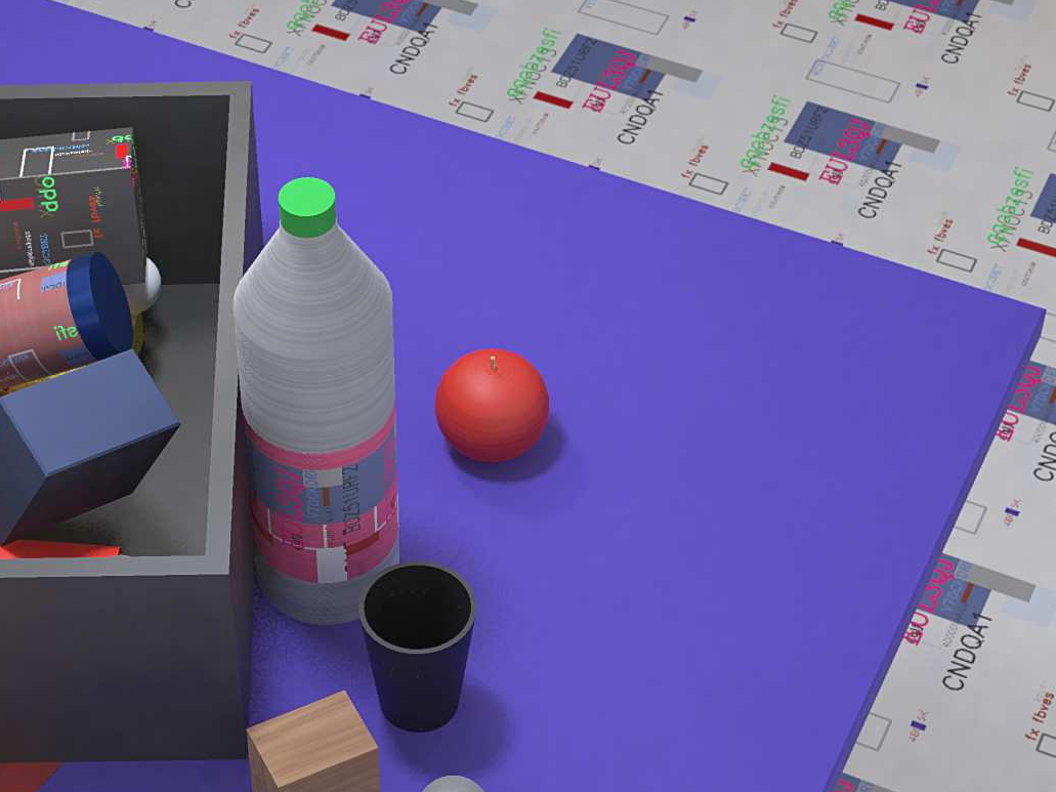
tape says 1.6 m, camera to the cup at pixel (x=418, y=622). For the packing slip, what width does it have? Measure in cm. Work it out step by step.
Distance = 160.0 cm (from the question)
Endpoints: (369, 657), (471, 634)
Size in the image = sqrt((471 - 369)^2 + (657 - 634)^2) = 105 px
Focal length: about 2720 px
Actual size = distance * size in the image / focal length = 160.0 * 105 / 2720 = 6.2 cm
